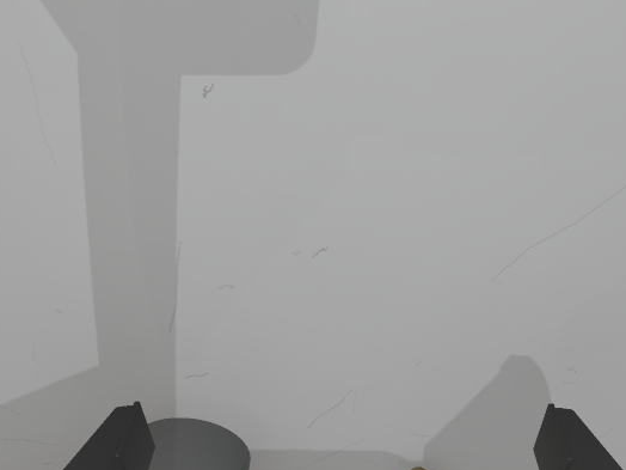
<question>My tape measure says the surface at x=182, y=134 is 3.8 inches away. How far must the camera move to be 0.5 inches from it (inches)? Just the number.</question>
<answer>3.3</answer>
